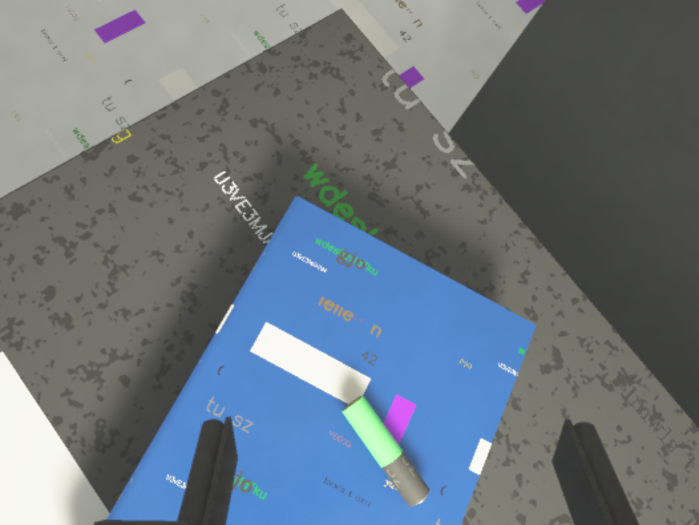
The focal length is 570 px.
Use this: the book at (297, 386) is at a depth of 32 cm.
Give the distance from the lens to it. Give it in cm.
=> 32 cm
